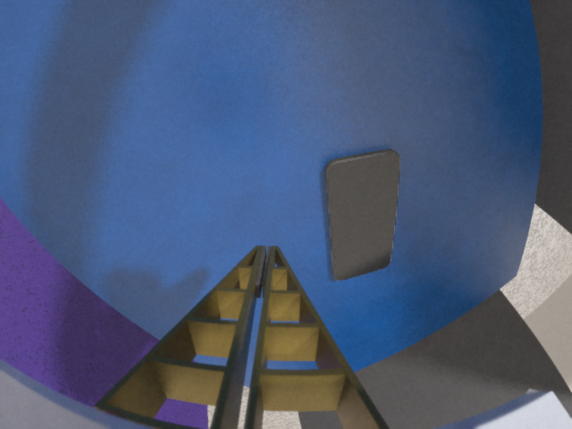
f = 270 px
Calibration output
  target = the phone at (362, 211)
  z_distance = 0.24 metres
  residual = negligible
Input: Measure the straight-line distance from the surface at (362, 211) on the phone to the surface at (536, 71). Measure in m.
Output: 0.285
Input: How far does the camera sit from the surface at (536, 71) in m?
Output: 0.186
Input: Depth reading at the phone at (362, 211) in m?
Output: 0.24
